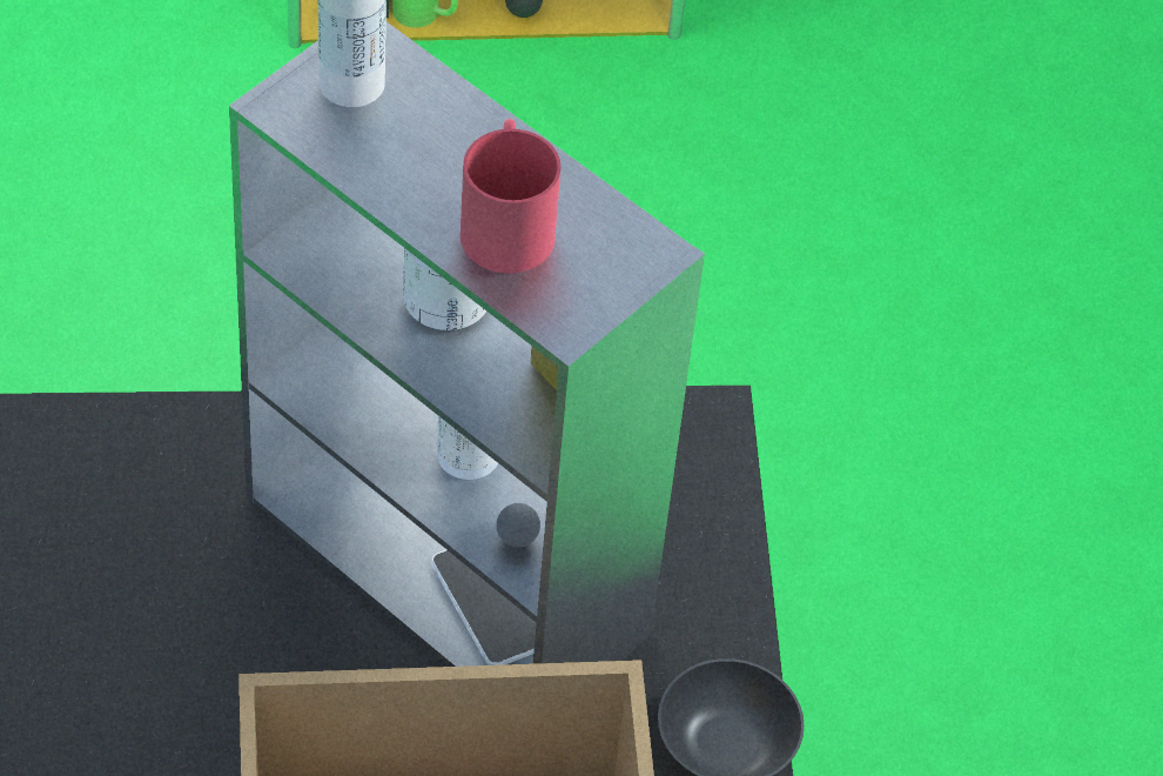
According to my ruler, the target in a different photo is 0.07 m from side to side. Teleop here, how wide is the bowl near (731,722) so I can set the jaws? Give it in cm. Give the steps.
Depth: about 323.5 cm
Opposite edges: (682, 673), (779, 770)
Size in pixels = sqrt((779 - 682)^2 + (770 - 673)^2) = 137 px
Focal length: about 3230 px
Physical size = depth * size in pixels / focal length = 323.5 * 137 / 3230 = 13.7 cm
